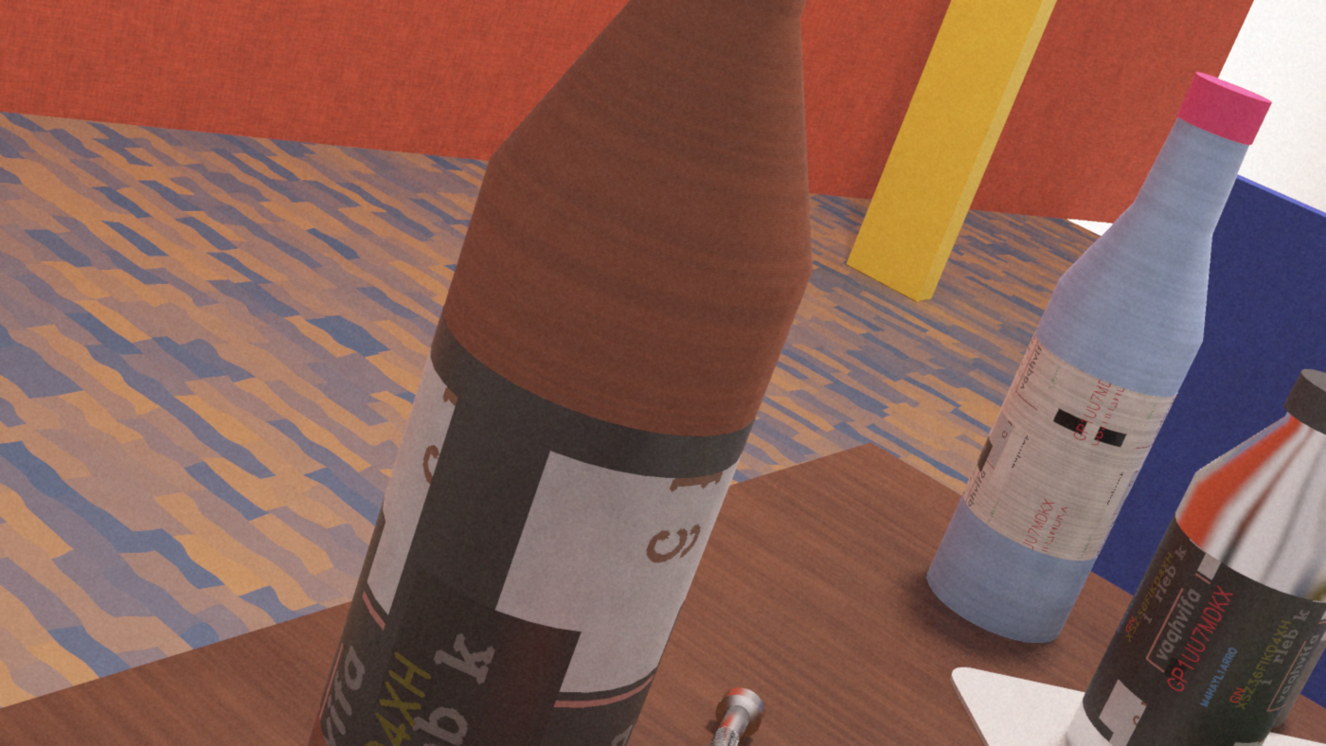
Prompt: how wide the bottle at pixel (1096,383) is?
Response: 5.8 cm

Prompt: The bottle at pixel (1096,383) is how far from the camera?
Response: 64.3 cm

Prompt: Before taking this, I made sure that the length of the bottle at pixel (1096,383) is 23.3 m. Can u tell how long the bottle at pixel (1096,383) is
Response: Roughly 23.3 cm. The 23.3 m figure must have the wrong number or unit.

